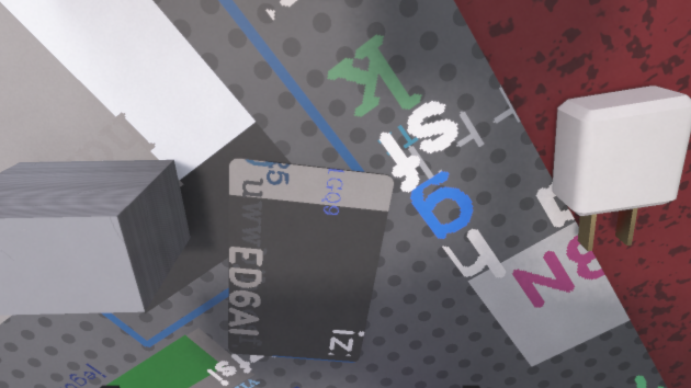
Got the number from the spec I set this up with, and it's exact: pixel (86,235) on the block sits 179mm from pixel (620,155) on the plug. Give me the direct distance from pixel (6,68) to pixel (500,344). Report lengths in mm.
248mm
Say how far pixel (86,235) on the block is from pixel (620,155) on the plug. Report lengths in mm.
179mm
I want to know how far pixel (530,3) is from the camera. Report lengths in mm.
144mm
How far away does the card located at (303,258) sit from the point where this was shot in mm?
186mm
